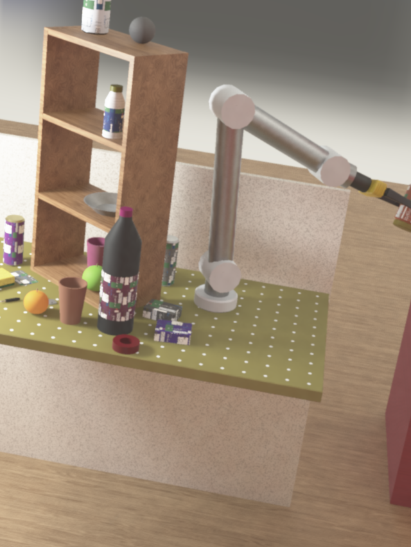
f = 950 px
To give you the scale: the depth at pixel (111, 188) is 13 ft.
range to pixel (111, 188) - 13 ft
